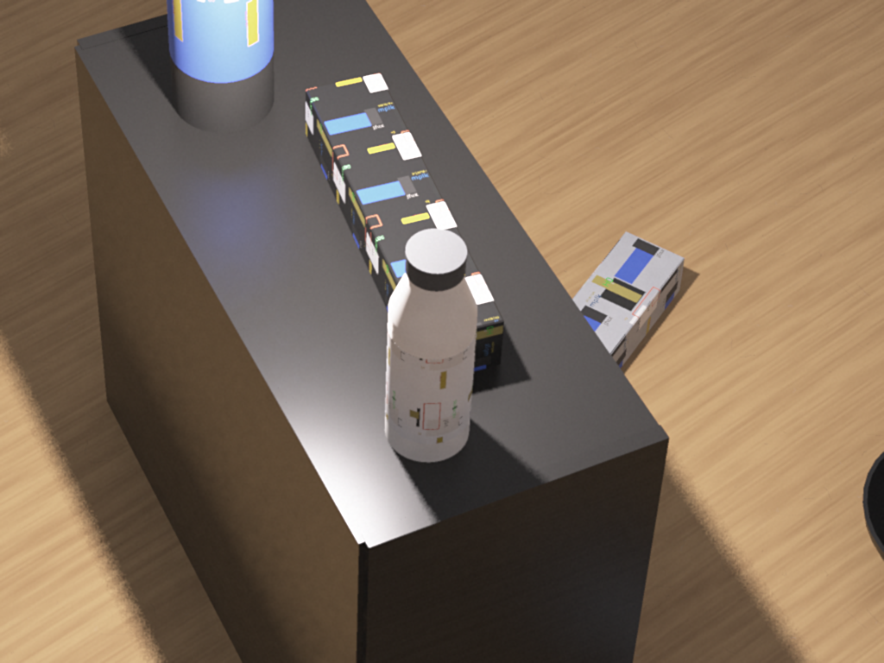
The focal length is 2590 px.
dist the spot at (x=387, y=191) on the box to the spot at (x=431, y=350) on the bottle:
0.17m
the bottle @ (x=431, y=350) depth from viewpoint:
1.28m
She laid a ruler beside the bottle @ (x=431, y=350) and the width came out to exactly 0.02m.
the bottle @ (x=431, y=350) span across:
0.02m
